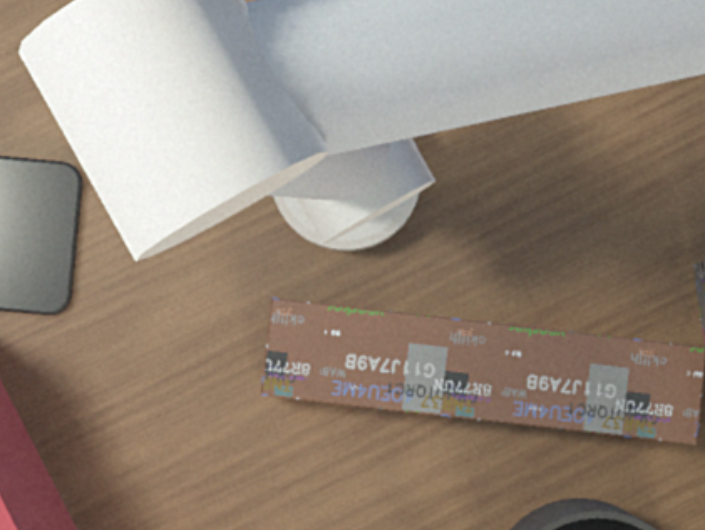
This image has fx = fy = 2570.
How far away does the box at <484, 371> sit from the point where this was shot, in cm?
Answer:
Depth: 119.1 centimeters.
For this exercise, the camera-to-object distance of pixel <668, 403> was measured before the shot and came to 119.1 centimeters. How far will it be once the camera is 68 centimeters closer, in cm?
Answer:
Going by the figure you gave, it's 51.1 centimeters.
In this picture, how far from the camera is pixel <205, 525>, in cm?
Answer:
It's 123.1 centimeters away.
